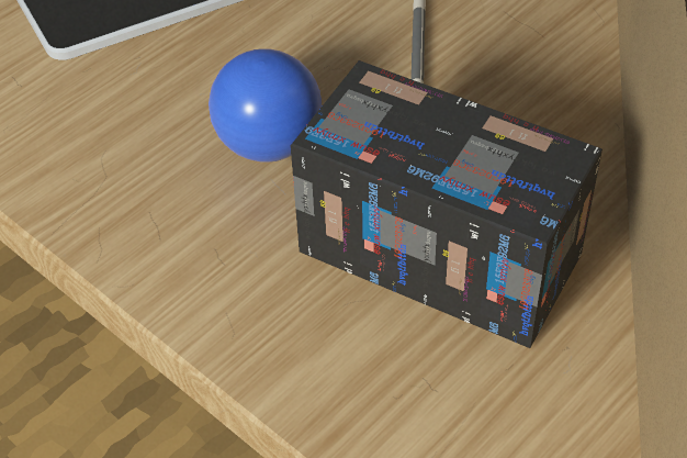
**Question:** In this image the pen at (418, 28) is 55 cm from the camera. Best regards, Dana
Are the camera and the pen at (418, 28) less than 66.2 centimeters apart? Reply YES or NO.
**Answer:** YES

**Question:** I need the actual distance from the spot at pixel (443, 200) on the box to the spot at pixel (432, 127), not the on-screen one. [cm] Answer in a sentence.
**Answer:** In the real scene, the spot at pixel (443, 200) on the box and the spot at pixel (432, 127) are separated by 3.4 centimeters, point to point.

